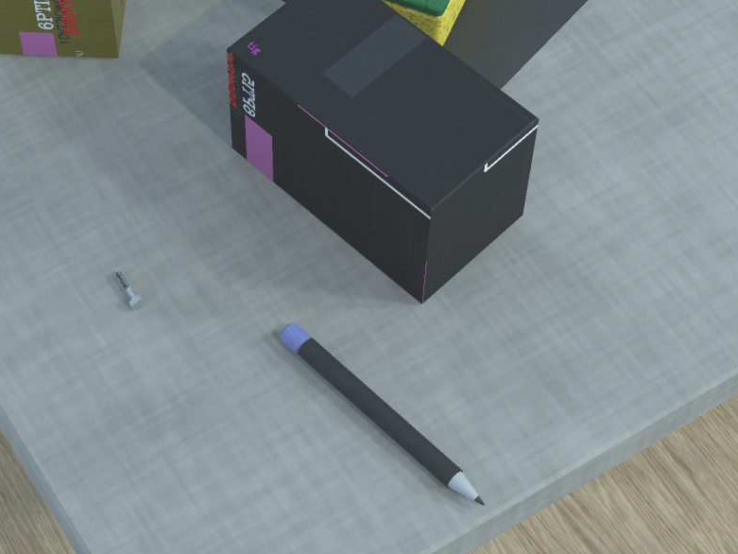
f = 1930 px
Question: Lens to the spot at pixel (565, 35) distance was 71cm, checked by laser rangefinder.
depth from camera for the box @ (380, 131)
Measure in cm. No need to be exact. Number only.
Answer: 61

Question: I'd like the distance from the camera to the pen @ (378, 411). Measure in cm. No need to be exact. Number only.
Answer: 62

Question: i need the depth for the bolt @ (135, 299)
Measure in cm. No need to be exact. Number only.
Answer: 64

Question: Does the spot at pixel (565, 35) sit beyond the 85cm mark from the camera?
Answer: No

